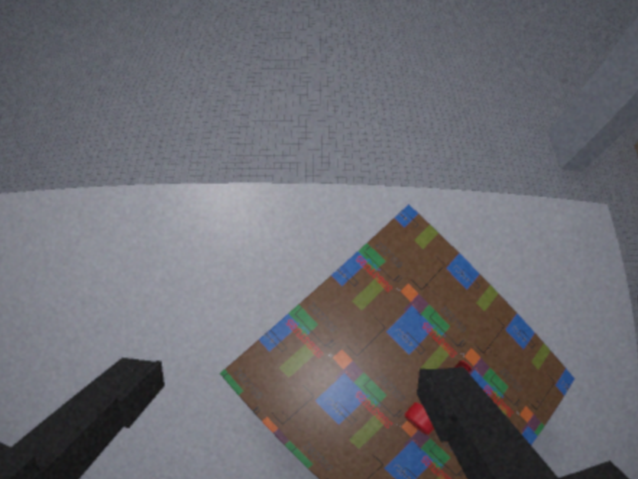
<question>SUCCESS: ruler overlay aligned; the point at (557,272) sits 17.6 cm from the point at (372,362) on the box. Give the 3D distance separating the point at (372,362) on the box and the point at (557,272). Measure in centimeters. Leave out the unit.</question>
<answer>17.6</answer>
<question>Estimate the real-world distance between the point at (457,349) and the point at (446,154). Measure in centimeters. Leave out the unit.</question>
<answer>99.1</answer>
